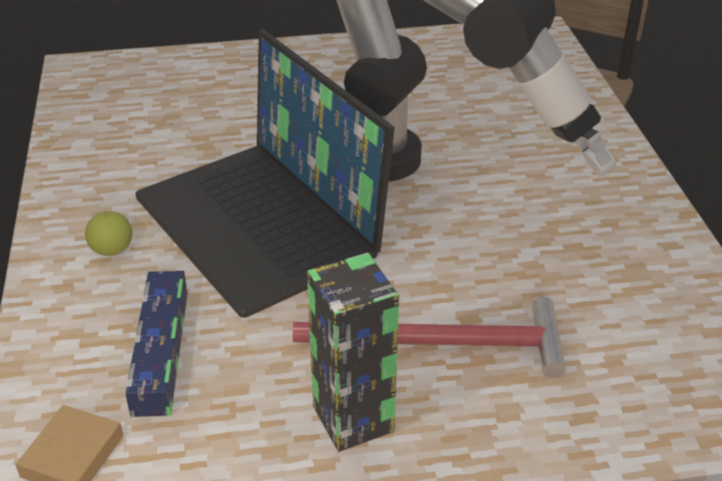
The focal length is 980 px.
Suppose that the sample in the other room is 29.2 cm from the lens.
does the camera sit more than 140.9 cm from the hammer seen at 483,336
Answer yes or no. no
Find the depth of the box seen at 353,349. That's 96.7 cm.
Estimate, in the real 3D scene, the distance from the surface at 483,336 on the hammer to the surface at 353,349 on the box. It's about 24.8 cm.
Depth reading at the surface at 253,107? About 159.7 cm from the camera.
